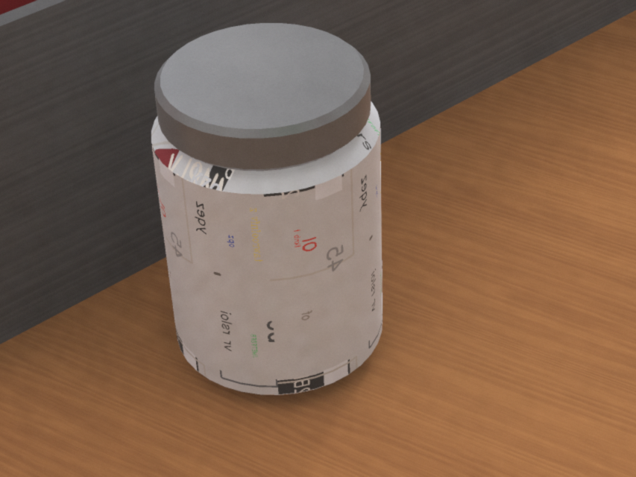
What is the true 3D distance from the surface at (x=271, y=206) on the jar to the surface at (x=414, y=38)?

Estimated: 182 mm.

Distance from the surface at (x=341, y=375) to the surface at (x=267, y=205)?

I'd say 80 mm.

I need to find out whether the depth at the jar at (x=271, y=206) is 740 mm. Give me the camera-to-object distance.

Its depth is about 424 mm.

